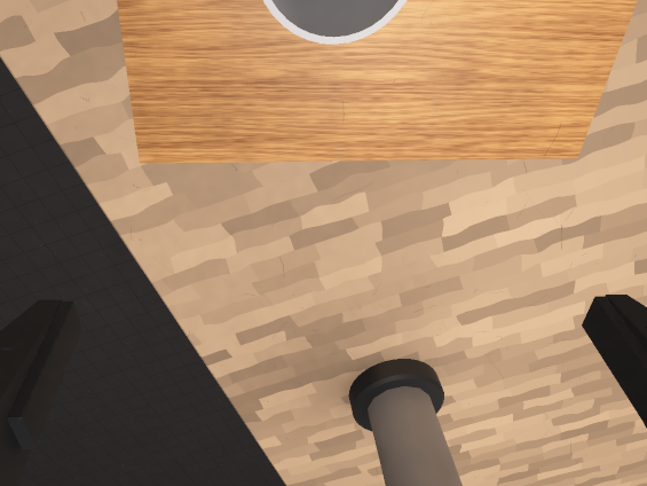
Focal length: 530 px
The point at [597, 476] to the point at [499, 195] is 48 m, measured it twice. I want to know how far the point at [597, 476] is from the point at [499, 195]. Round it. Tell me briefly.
That 48 m doesn't fit this picture. I'd estimate 48 centimeters.

